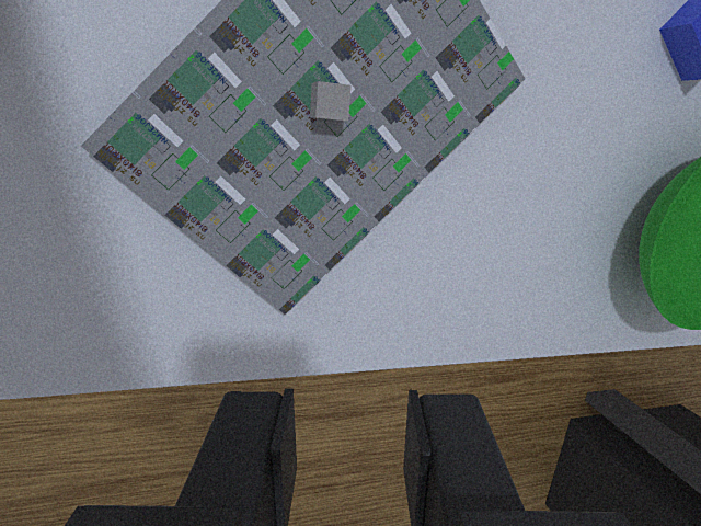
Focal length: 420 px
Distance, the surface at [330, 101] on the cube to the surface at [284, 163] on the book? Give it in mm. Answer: 50 mm
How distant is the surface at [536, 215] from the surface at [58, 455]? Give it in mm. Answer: 1165 mm
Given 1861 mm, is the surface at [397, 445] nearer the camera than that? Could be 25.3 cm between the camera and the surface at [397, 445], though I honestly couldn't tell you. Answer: yes
